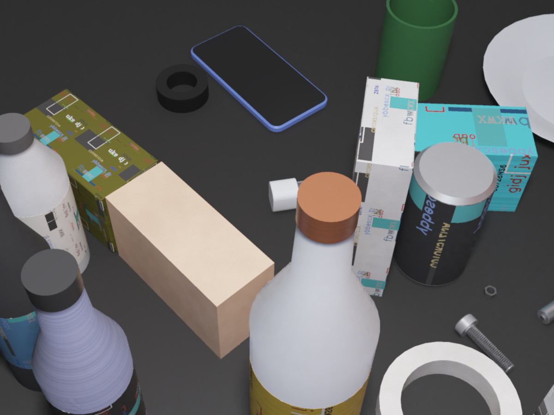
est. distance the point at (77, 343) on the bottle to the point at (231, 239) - 190 millimeters.
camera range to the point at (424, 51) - 779 millimeters.
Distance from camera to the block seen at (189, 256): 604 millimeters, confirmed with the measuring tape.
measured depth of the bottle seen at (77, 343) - 451 millimeters.
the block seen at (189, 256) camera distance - 604 millimeters.
